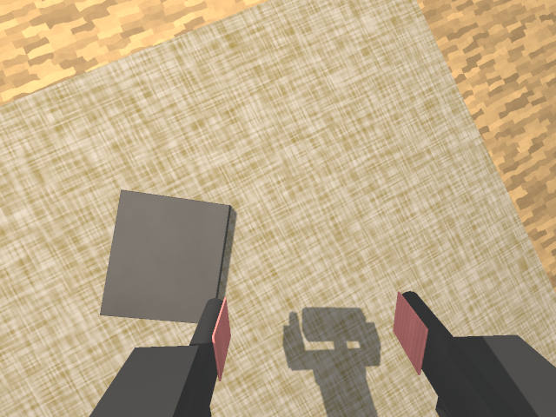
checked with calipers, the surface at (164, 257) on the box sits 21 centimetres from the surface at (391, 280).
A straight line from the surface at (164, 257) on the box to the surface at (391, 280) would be 21 centimetres long.
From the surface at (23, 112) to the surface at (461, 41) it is 134 centimetres.
